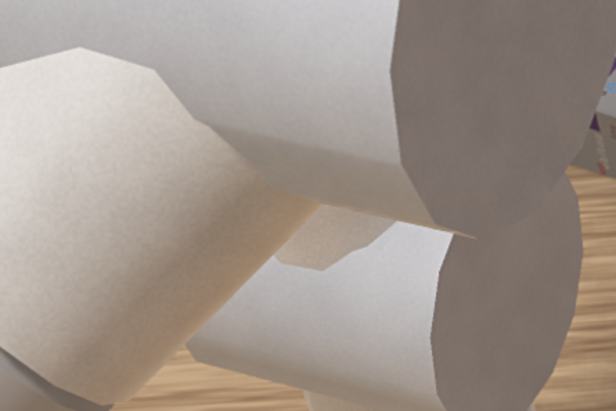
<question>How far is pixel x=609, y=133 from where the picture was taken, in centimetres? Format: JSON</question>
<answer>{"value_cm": 109.5}</answer>
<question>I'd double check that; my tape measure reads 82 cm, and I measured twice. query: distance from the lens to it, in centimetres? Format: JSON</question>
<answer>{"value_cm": 82}</answer>
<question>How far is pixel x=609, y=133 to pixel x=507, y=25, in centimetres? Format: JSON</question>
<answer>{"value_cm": 39.5}</answer>
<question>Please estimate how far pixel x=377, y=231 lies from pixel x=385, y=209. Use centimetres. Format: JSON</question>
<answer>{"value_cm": 22.8}</answer>
